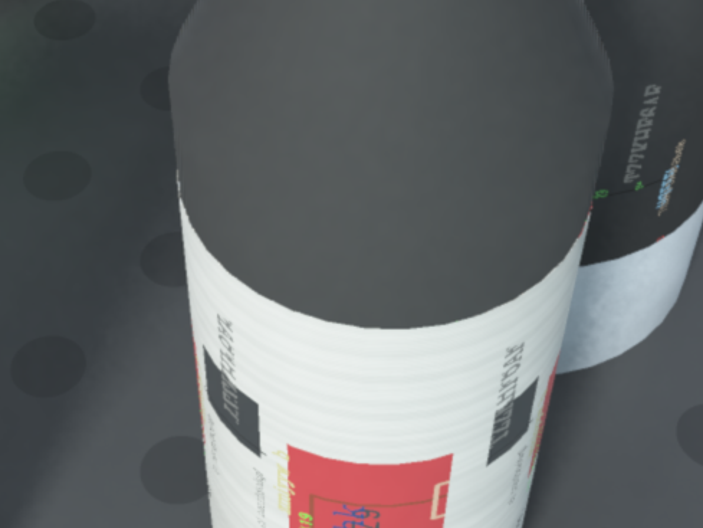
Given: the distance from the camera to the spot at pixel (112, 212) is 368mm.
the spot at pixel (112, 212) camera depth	368mm
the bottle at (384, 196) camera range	188mm
